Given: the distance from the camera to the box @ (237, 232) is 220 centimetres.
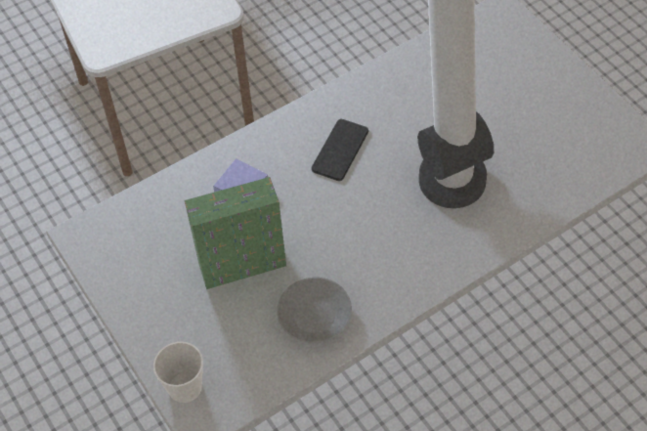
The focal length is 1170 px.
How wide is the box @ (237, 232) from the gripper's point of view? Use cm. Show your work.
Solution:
Depth: about 220.0 cm (from the question)
Opposite edges: (194, 245), (281, 221)
Size in the image = sqrt((281 - 194)^2 + (245 - 221)^2) = 90 px
True size = depth * size in the image / focal length = 220.0 * 90 / 1170 = 16.9 cm
